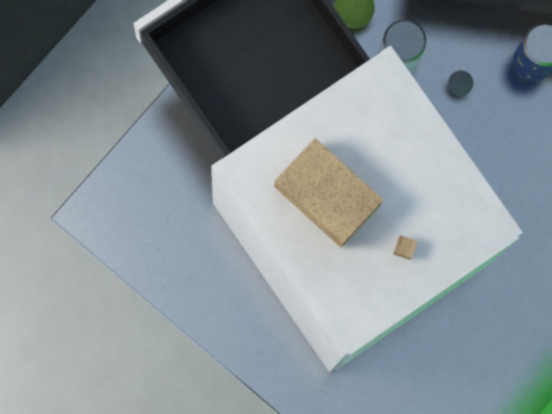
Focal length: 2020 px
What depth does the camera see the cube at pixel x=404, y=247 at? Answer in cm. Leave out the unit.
273
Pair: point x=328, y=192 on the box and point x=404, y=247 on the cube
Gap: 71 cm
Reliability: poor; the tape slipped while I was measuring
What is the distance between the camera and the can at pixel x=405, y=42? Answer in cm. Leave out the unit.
304
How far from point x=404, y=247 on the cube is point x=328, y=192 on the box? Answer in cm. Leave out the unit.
13
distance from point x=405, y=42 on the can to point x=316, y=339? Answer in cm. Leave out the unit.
47
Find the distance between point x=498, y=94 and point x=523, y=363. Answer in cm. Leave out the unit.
42
